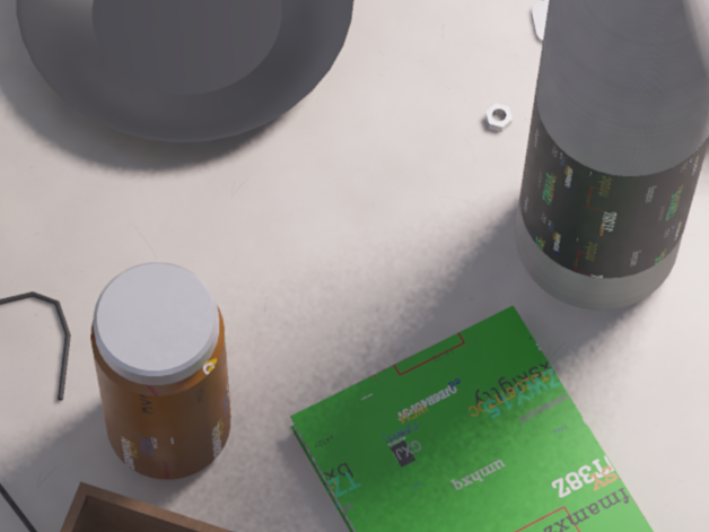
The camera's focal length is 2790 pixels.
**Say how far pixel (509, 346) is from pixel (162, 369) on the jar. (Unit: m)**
~0.22 metres.

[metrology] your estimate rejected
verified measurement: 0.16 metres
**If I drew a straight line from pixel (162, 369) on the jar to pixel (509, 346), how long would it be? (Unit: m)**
0.16 metres.

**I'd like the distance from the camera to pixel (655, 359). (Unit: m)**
~1.06 metres.

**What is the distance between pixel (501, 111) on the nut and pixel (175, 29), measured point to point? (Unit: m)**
~0.13 metres.

